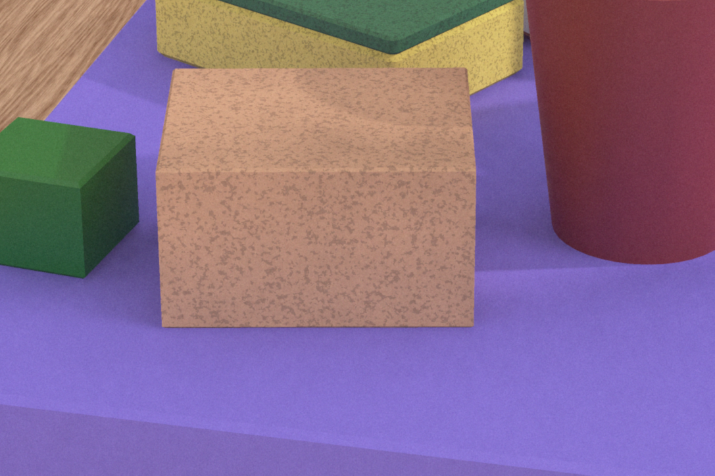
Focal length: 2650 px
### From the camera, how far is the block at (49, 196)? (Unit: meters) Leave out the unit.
0.728

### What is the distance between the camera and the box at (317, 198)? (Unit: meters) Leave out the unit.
0.692

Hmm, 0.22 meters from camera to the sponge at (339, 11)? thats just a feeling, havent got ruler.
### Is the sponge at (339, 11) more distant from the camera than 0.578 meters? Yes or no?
yes

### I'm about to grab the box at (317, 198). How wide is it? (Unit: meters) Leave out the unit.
0.083

